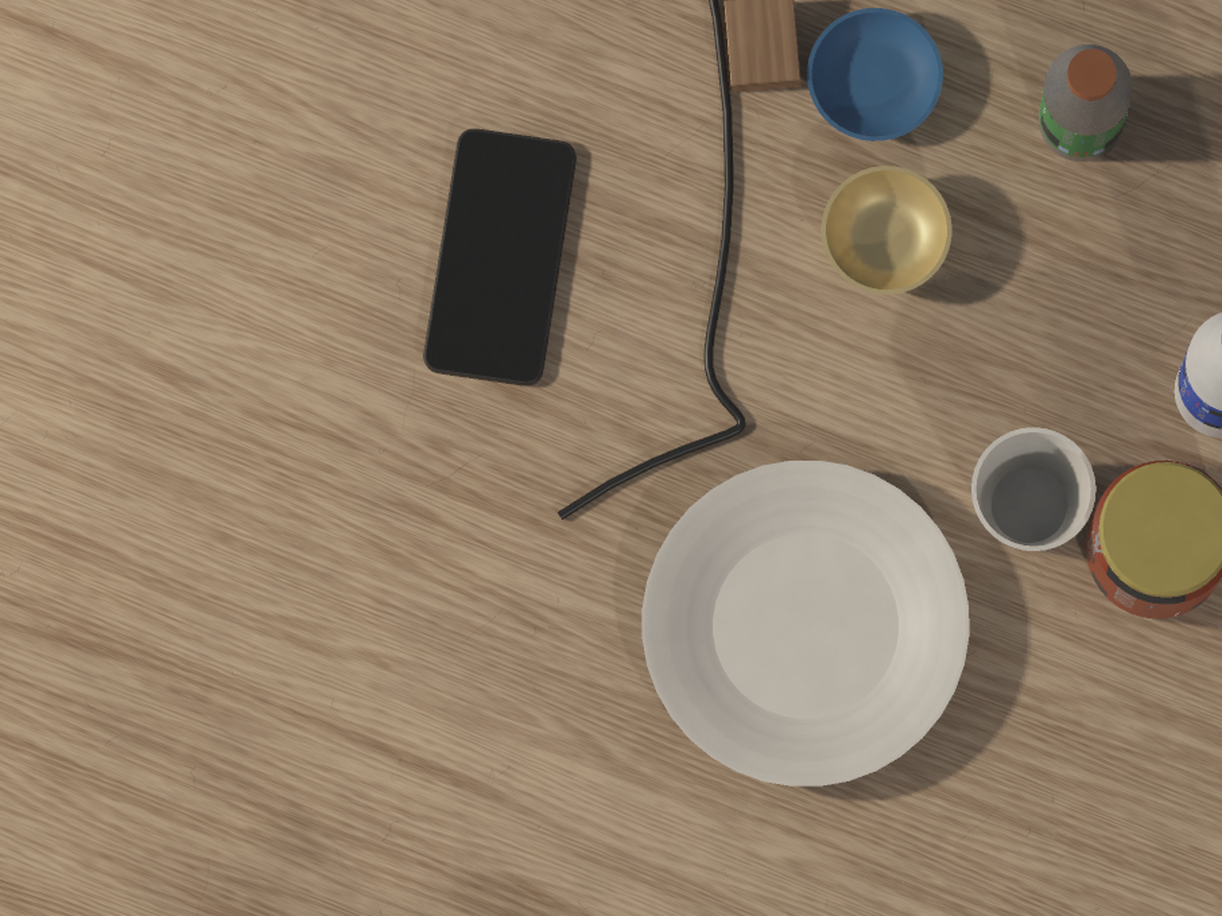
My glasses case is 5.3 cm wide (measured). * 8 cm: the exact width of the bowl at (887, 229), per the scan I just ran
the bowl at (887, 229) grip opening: 8 cm
